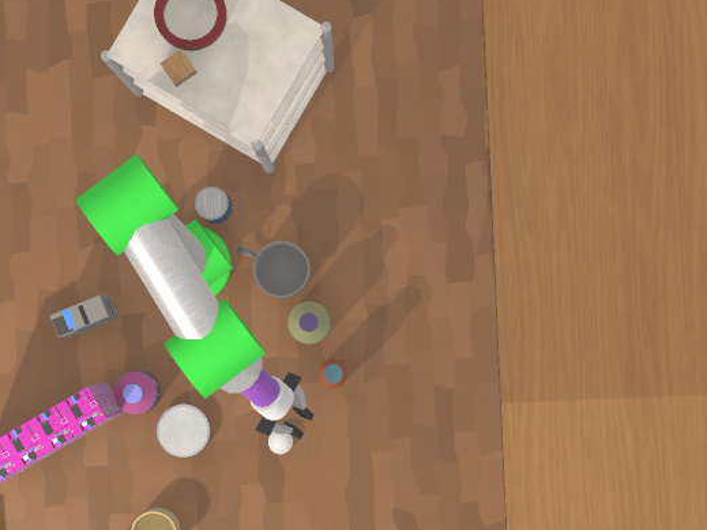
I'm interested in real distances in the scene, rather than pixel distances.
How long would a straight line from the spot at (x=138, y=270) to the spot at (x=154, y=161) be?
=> 58 cm
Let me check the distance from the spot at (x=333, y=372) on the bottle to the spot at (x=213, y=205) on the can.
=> 32 cm
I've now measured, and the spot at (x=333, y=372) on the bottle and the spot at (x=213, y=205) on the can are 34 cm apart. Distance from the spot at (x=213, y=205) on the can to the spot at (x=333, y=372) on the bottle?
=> 34 cm
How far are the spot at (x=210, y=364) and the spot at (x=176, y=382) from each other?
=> 58 cm
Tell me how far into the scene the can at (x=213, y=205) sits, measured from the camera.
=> 392 cm
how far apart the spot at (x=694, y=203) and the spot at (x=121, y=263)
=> 133 cm
